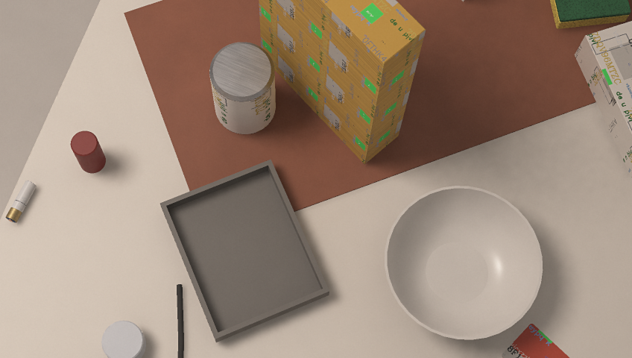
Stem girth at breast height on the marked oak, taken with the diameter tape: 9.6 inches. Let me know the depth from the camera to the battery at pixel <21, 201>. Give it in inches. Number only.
51
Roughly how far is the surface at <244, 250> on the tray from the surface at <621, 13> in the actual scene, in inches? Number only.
21.9
